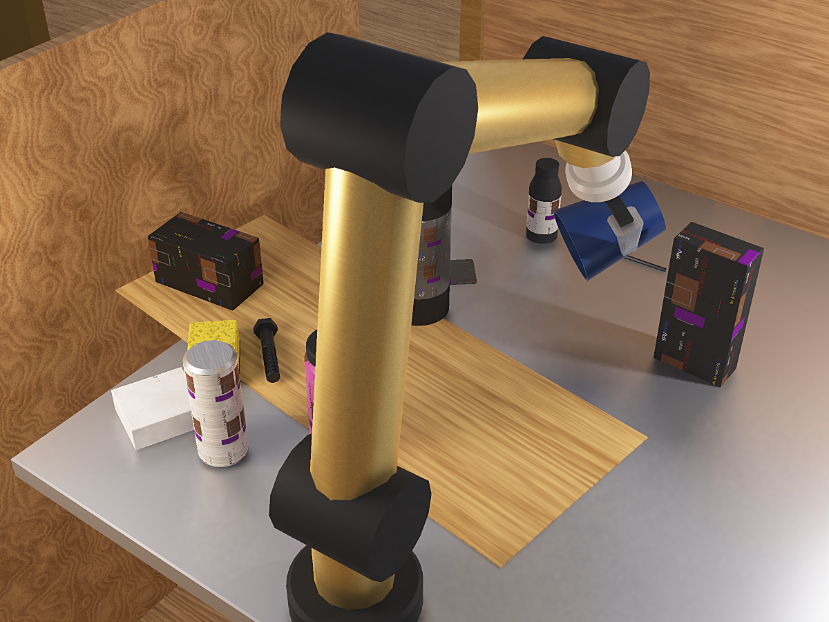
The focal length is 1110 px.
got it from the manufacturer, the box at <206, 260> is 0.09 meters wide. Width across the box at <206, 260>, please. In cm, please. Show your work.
Real span ≈ 9.0 cm, as given
Answer: 9.0 cm
